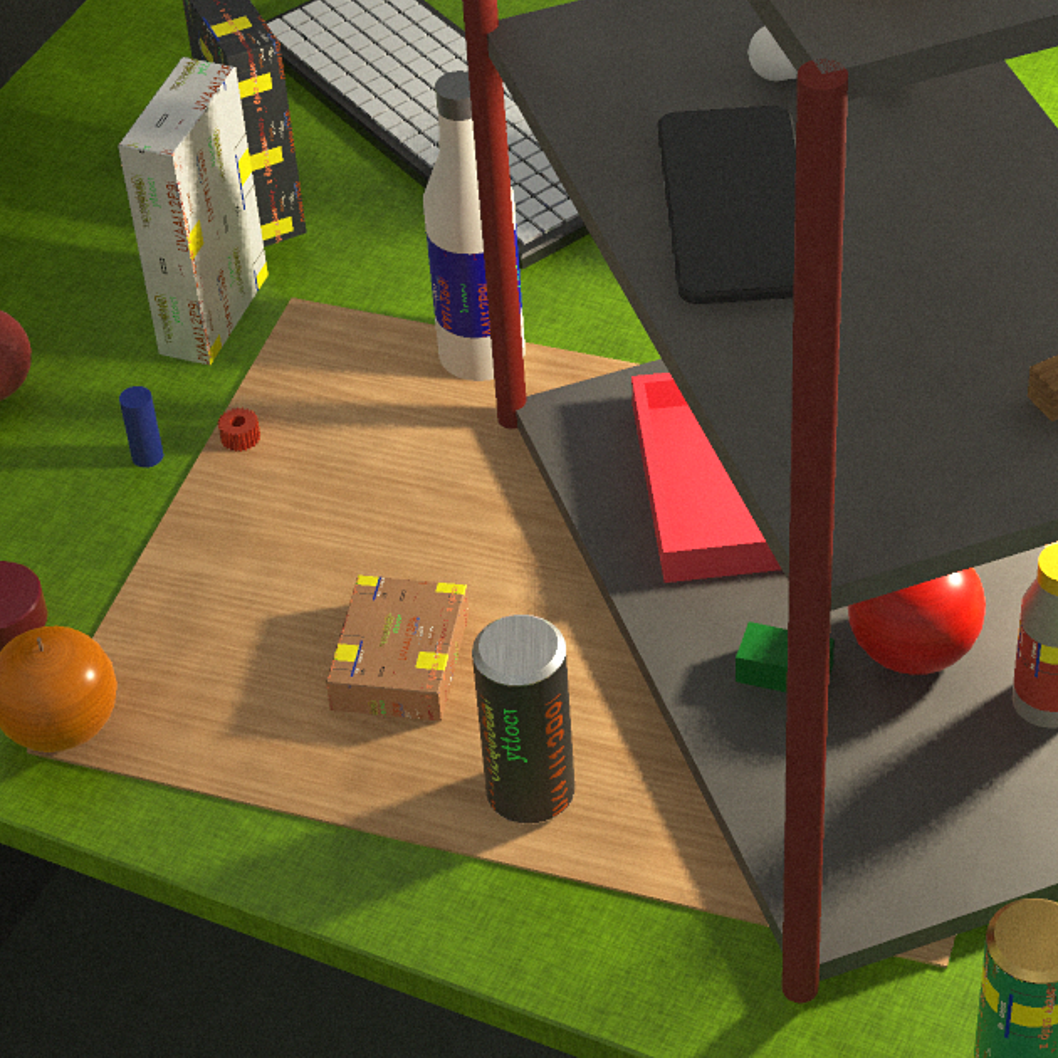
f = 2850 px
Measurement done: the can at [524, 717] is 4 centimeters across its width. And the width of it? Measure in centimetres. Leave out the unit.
4
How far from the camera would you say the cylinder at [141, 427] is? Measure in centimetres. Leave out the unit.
145
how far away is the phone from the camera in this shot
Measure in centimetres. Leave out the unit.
121
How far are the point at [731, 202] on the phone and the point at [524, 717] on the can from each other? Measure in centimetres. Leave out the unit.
24
